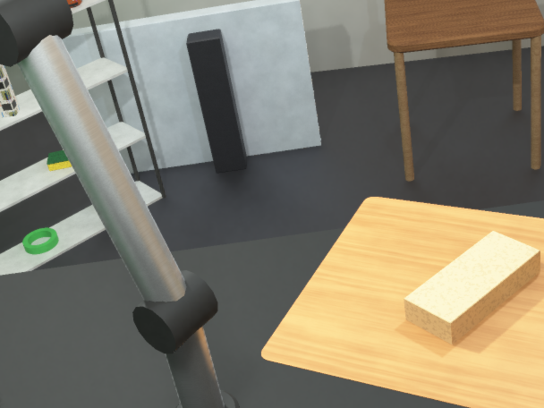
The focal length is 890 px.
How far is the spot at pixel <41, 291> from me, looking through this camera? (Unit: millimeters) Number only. 1179
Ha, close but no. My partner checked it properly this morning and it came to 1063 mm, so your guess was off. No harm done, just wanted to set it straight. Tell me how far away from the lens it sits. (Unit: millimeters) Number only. 1063
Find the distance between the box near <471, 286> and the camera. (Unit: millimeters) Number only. 896
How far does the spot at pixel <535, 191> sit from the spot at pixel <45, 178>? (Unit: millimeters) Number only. 1306
